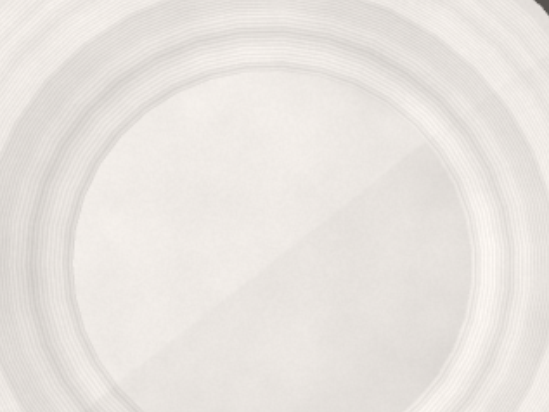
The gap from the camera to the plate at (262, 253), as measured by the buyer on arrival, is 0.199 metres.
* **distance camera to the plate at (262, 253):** 0.199 metres
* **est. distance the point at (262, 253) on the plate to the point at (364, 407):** 0.042 metres
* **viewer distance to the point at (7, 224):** 0.195 metres
